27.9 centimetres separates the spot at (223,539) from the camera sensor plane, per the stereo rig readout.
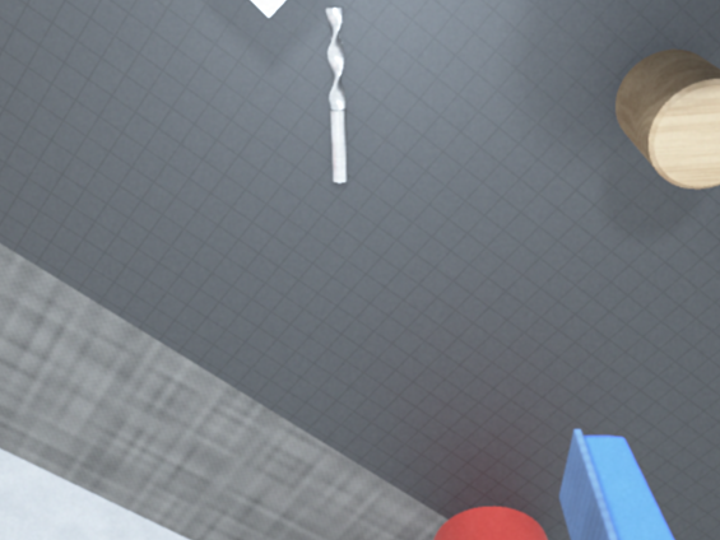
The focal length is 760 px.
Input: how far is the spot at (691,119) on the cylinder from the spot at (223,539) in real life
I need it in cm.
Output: 21.2 centimetres
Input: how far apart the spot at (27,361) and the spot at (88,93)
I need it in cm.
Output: 9.4 centimetres
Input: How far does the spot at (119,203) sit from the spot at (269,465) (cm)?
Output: 10.4 centimetres
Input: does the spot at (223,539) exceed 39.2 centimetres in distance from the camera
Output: nope
